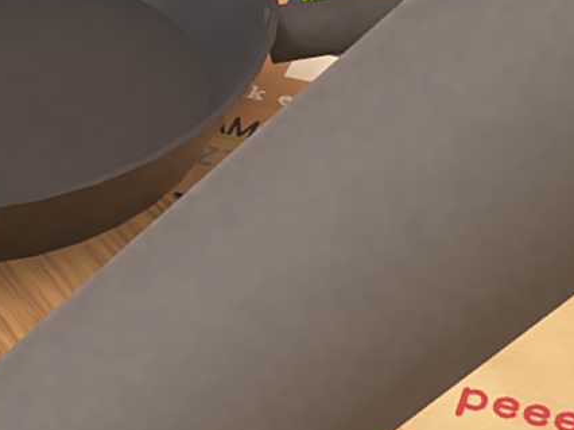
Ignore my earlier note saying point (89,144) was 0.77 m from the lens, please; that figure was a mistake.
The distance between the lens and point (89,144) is 0.606 m.
